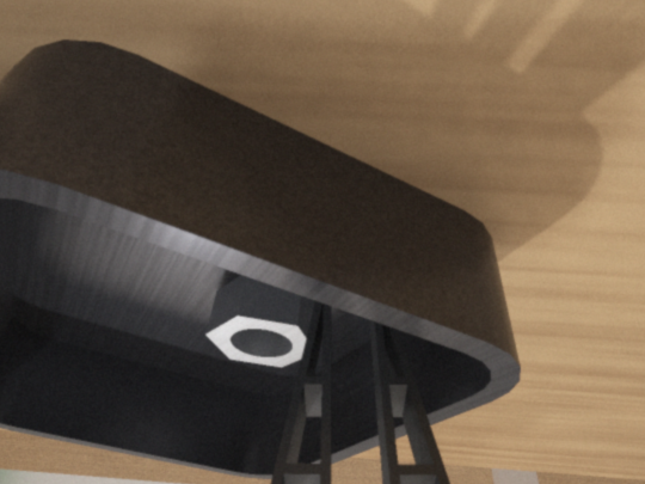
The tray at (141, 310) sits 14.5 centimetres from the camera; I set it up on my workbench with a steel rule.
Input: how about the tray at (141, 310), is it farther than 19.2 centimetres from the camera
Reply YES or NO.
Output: NO
